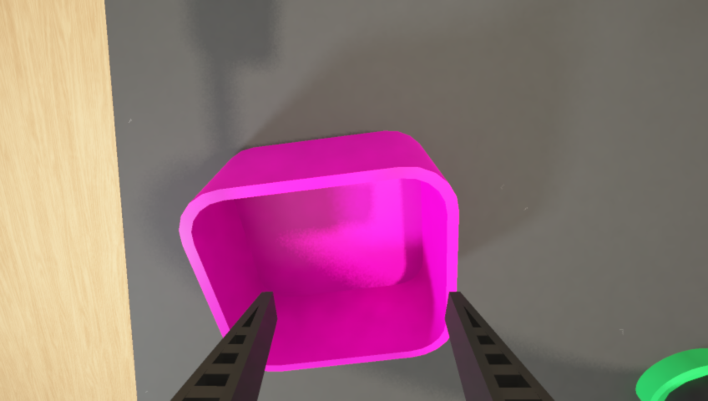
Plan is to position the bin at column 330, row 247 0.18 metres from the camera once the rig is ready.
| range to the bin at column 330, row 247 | 0.243 metres |
